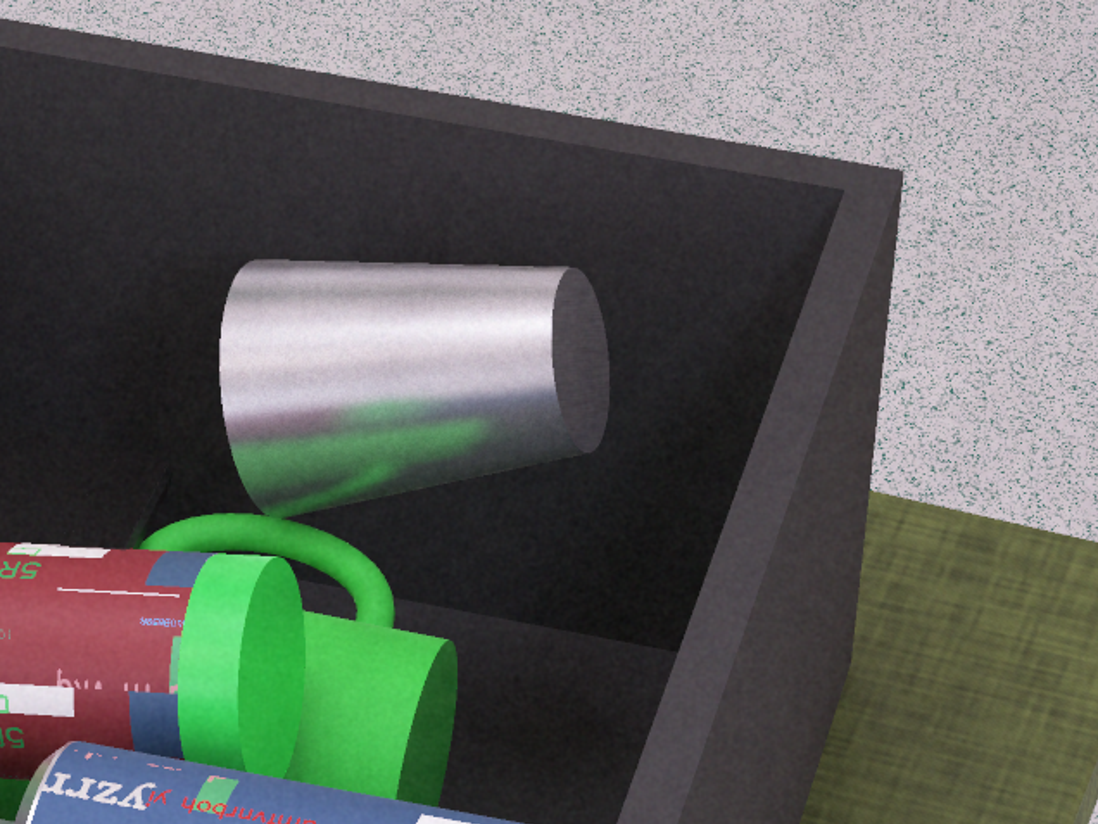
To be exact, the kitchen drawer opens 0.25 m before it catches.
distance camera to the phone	1.4 m.
